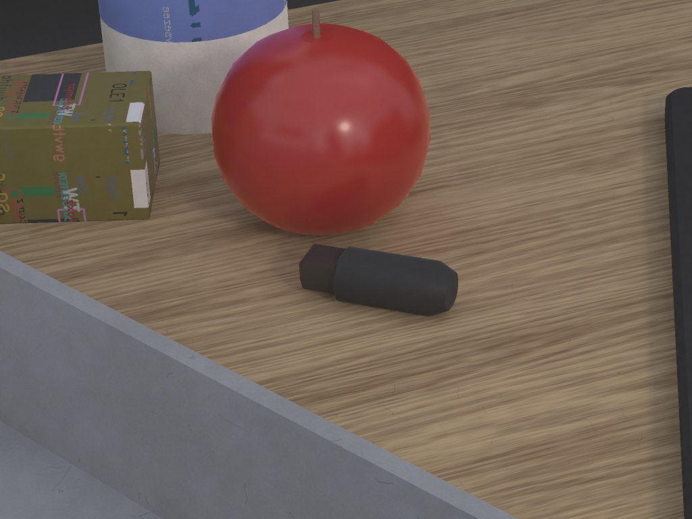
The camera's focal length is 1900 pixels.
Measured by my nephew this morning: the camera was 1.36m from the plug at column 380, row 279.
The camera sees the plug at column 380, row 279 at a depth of 1.36m.
